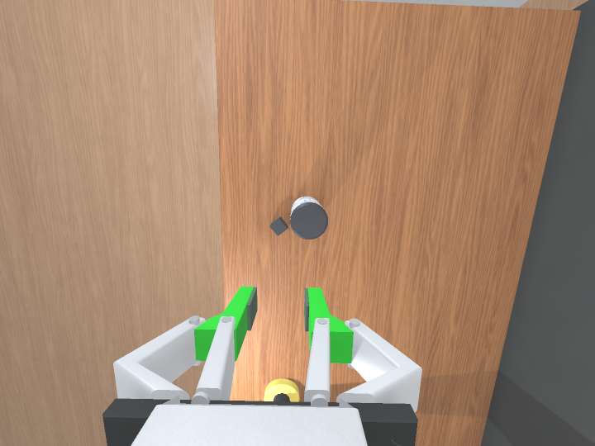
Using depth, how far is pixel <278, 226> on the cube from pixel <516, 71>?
57 cm

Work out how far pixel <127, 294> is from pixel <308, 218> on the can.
158.6 cm

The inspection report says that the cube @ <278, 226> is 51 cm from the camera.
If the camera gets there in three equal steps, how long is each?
17 cm

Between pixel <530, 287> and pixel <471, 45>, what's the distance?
53.5 cm

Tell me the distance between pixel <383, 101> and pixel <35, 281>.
213.2 cm

